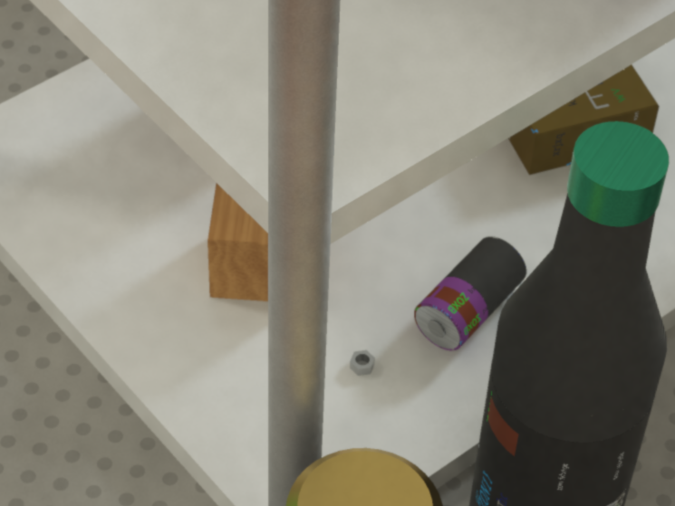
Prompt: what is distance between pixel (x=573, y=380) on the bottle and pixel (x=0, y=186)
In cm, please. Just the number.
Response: 33.7

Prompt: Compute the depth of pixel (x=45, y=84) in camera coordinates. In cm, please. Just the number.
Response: 89

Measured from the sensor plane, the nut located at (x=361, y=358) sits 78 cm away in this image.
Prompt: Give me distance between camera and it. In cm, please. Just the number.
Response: 78

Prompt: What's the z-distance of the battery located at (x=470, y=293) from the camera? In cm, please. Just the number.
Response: 77.6

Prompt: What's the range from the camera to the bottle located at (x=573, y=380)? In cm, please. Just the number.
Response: 61.5

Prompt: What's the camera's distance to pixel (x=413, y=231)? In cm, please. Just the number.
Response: 83.1

